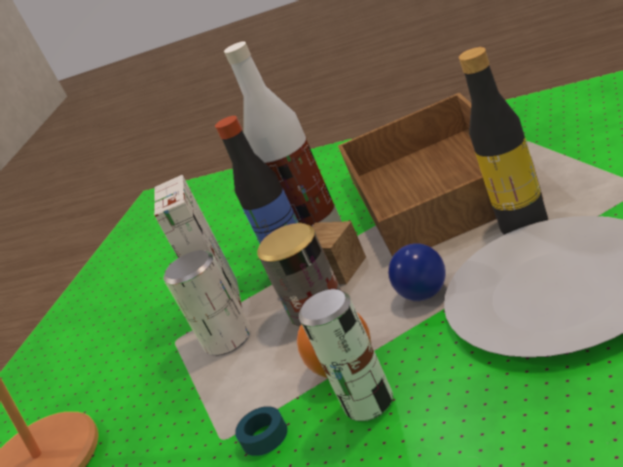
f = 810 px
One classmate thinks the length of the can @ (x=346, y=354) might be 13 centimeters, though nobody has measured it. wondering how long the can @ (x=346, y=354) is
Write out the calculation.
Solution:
Distance: about 80.0 cm
Opposite edges: (317, 293), (377, 416)
Span in the image = sqrt((377 - 317)^2 + (416 - 293)^2) = 137 px
Actual span = distance * span in the image / focal length = 80.0 * 137 / 810 = 13.5 cm
